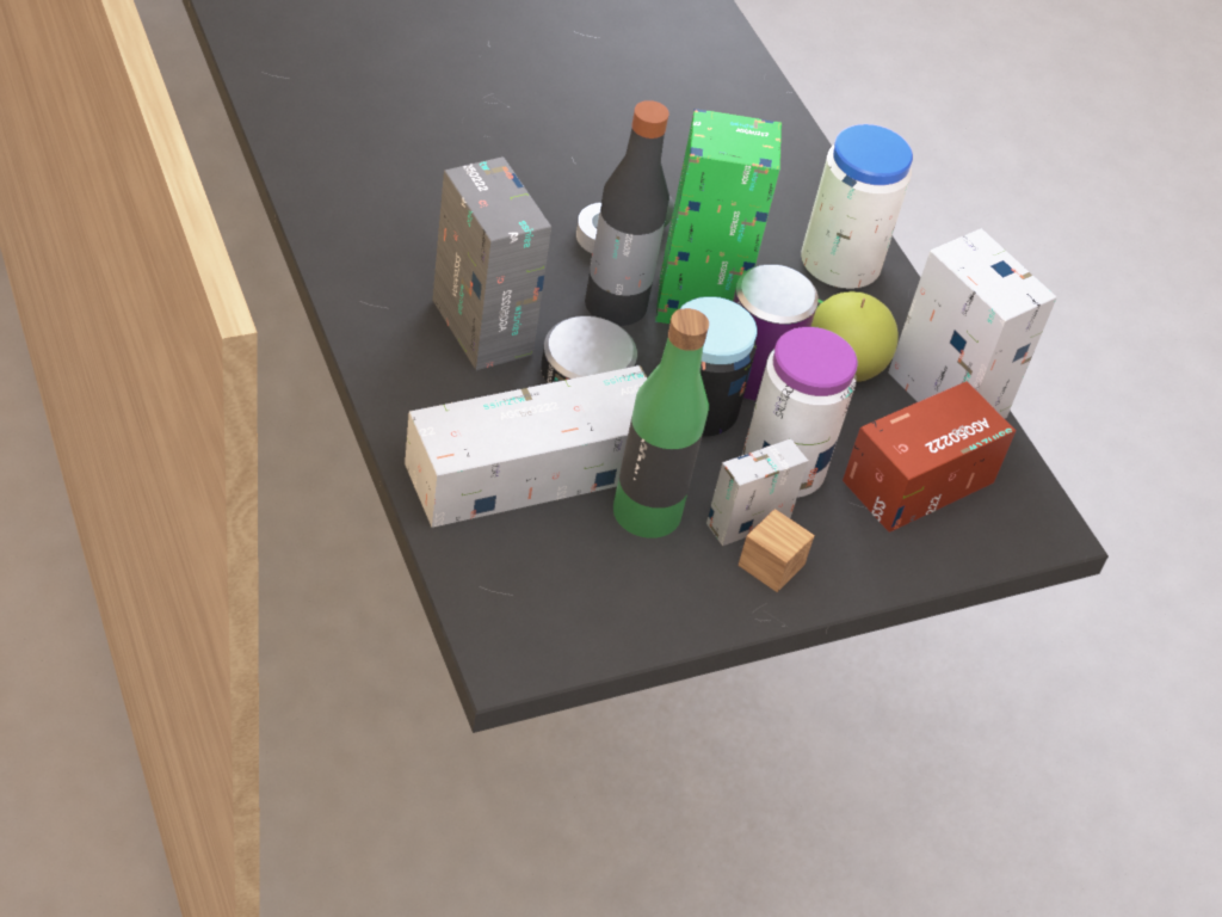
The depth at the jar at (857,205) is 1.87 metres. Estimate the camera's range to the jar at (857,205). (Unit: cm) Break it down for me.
Depth = 187.0 cm (given)
So the depth is 187.0 cm.
